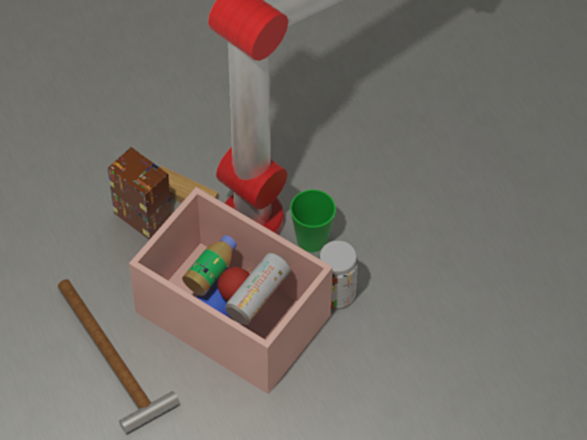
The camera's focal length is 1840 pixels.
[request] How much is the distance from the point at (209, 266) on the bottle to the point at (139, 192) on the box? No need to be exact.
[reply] It's about 0.2 m.
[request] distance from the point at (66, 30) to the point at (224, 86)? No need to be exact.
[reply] My estimate is 0.4 m.
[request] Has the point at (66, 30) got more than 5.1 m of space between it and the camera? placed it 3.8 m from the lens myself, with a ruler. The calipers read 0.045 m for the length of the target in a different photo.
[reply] no
